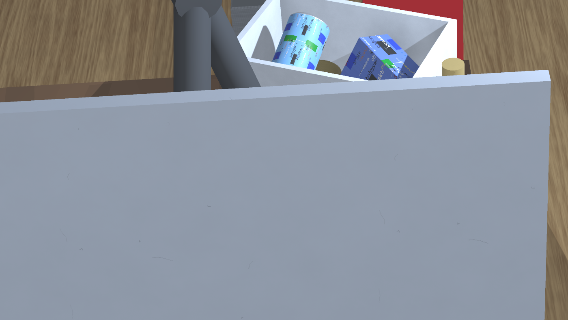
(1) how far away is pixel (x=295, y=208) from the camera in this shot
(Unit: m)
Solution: 1.86 m
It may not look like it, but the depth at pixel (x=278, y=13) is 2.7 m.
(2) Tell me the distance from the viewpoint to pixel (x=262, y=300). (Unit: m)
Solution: 1.92 m
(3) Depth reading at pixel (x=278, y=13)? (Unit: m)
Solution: 2.7 m
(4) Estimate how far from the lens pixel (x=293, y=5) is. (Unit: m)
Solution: 2.69 m
